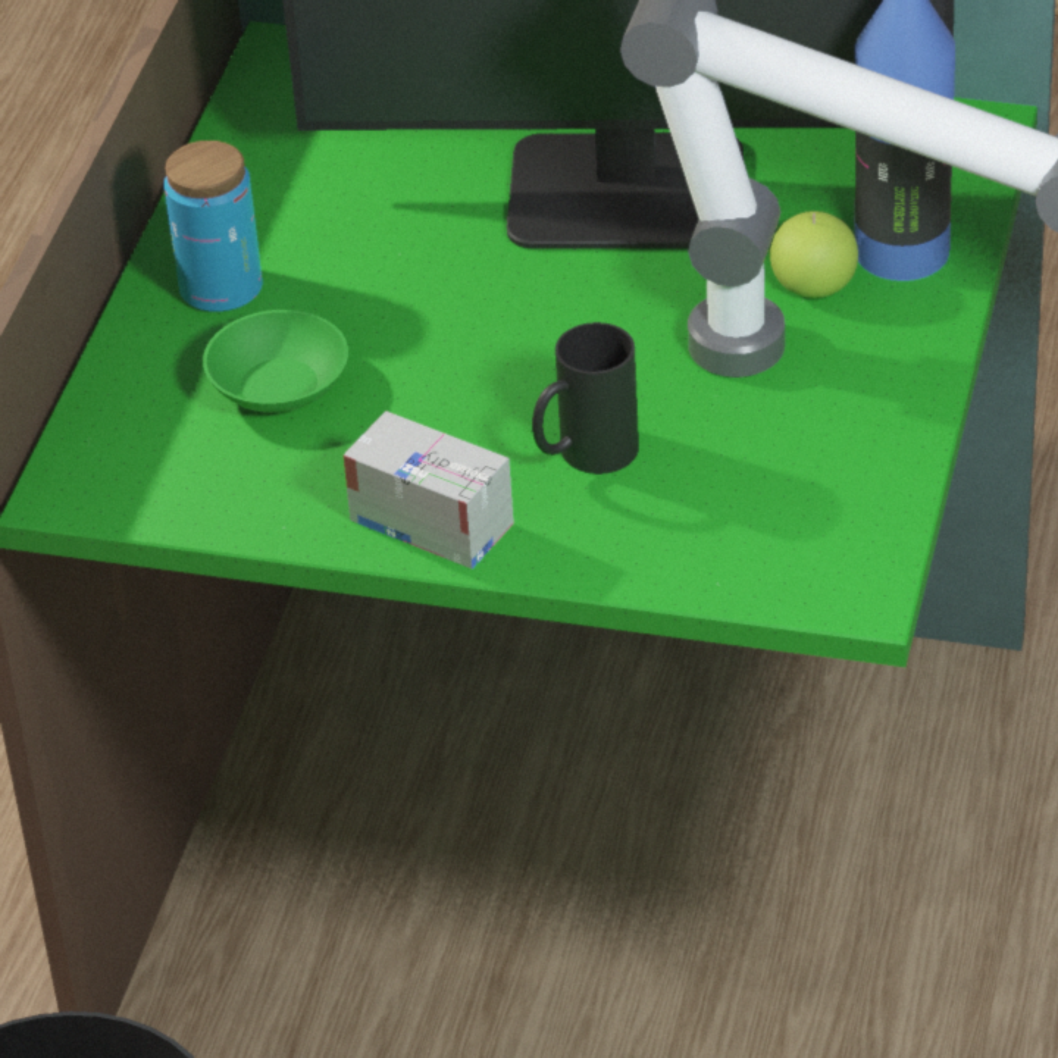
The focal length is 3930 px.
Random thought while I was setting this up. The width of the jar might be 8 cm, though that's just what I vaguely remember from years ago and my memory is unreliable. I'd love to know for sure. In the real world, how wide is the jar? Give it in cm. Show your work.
Depth ≈ 353.8 cm
Endpoints: (171, 232), (254, 220)
Size in pixels = √((254 - 171)² + (232 - 220)²) = 84 px
Real size = depth · size in pixels / focal length = 353.8 · 84 / 3930 = 7.6 cm
